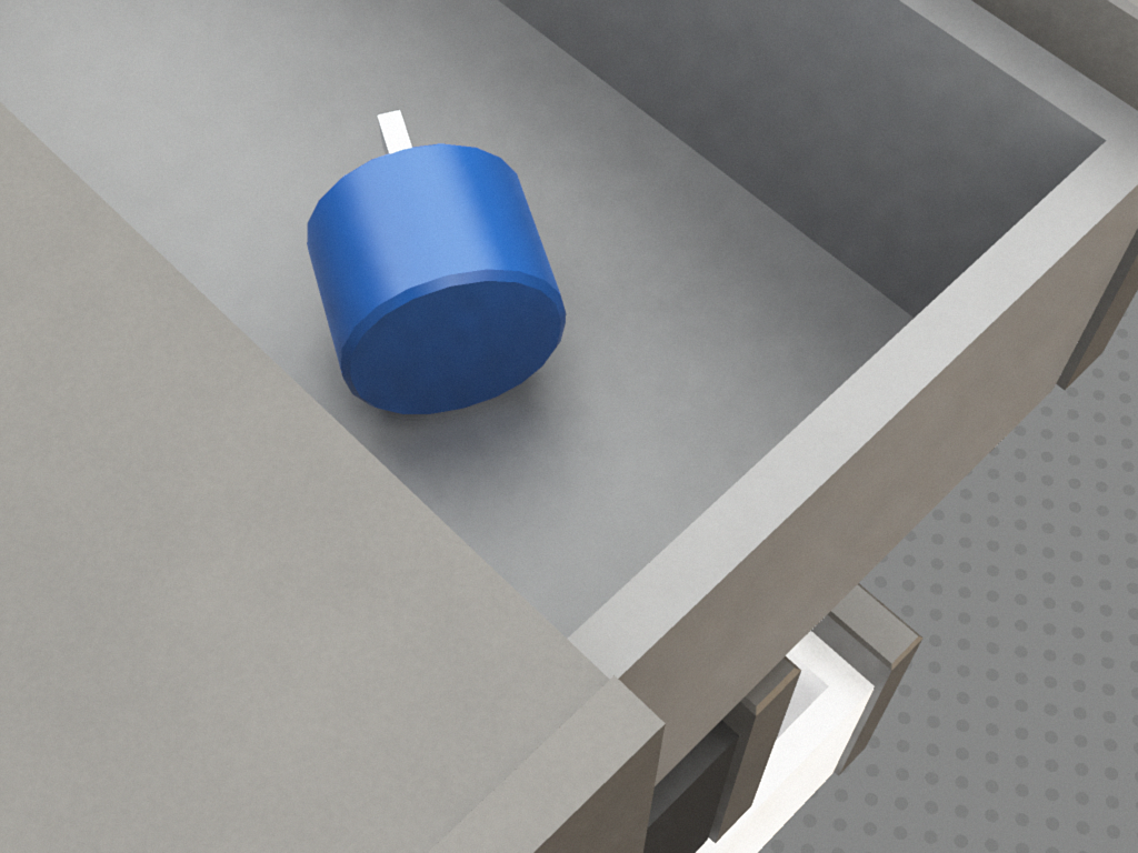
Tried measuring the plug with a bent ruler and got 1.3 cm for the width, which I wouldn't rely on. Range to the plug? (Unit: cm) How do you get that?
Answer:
Actual span ≈ 3.8 cm
Edges: (319, 289), (537, 230)
Apparent span = √((537 - 319)² + (289 - 230)²) = 226 px
Focal length ≈ 1580 px
Distance = focal length × actual span / apparent span = 1580 × 3.8 / 226 = 26.6 cm
